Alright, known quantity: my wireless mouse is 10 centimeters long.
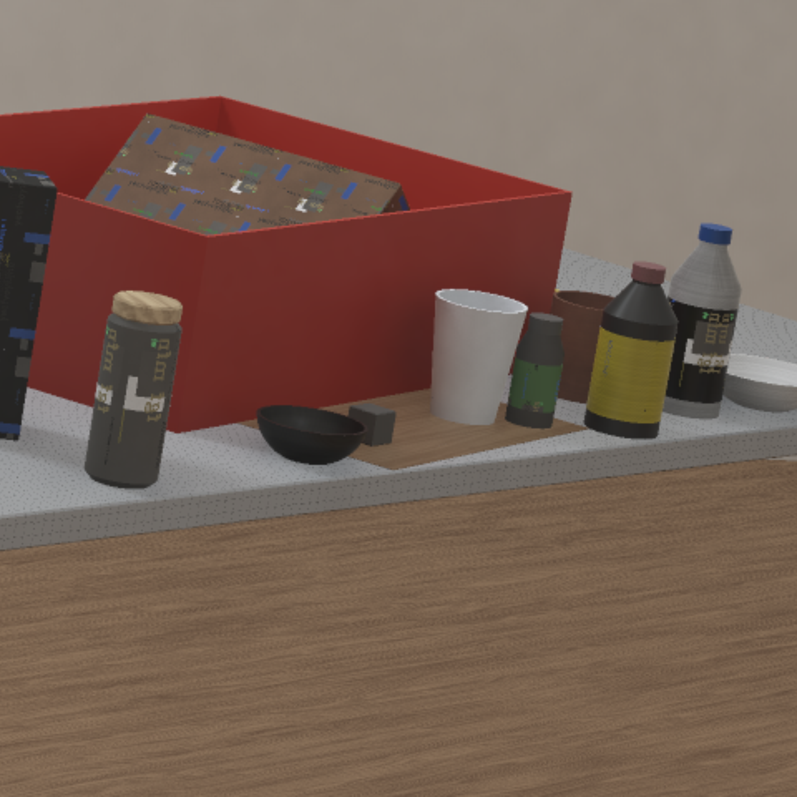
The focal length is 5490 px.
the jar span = 16 centimeters.
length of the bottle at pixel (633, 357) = 16 centimeters.
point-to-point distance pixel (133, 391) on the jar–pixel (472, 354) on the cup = 52 centimeters.
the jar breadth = 6 centimeters.
